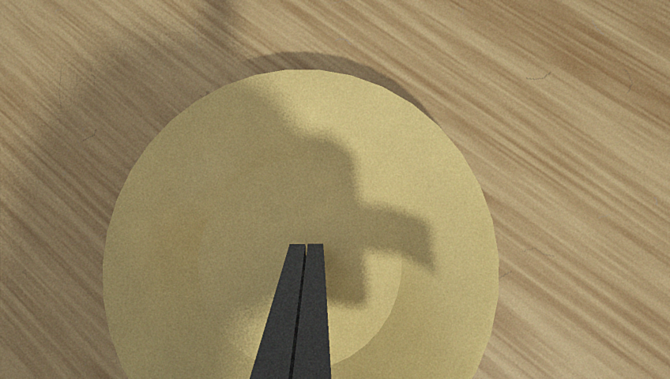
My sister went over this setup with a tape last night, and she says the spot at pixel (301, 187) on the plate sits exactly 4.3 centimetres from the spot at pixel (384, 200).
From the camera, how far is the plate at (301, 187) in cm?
21.7 centimetres.

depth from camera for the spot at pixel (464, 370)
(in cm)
17.7 centimetres.

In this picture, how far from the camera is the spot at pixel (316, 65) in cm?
23 centimetres.

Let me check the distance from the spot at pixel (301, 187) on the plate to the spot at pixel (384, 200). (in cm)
4.3 centimetres.

